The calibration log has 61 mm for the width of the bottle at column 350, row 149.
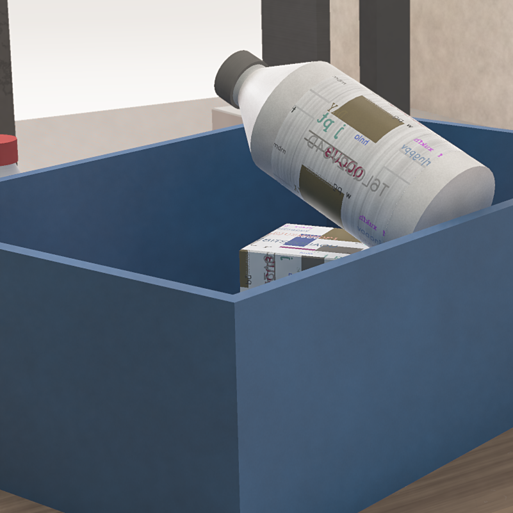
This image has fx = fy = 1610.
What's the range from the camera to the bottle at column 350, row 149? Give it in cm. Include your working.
Physical size: about 6.1 cm (your figure)
Endpoints: (309, 204), (381, 97)
Size in the image = sqrt((381 - 309)^2 + (204 - 97)^2) = 129 px
Distance from the camera = focal length * physical size / size in the image = 1610 * 6.1 / 129 = 76.1 cm
